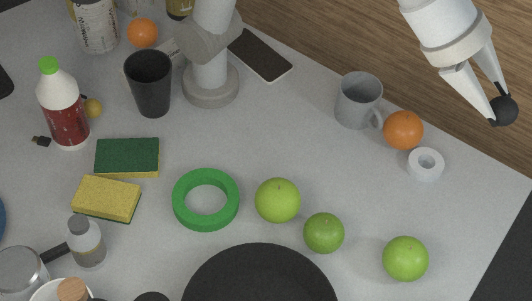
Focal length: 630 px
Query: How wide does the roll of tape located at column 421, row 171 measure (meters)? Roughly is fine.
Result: about 0.06 m
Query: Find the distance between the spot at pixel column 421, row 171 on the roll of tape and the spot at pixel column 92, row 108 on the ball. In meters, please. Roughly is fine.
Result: about 0.61 m
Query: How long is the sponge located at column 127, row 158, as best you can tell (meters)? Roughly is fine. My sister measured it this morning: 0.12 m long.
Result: 0.12 m
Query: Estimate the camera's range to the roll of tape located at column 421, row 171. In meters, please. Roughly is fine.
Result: about 1.19 m
